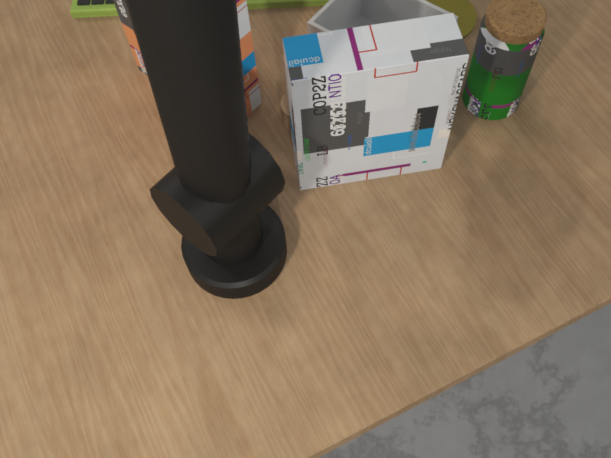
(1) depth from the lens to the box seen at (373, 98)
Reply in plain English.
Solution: It's about 62.5 cm away.
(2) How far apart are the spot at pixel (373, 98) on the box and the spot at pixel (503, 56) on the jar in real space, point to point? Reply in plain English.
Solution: Roughly 16.2 cm in a straight line.
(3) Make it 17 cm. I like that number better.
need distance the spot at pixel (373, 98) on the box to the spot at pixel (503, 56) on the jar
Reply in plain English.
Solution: I get 16.2 cm.
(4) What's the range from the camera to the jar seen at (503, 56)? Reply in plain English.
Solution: The jar seen at (503, 56) sits about 68.5 cm away.
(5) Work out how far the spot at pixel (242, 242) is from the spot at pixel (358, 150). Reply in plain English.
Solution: Around 16.3 cm, point to point.
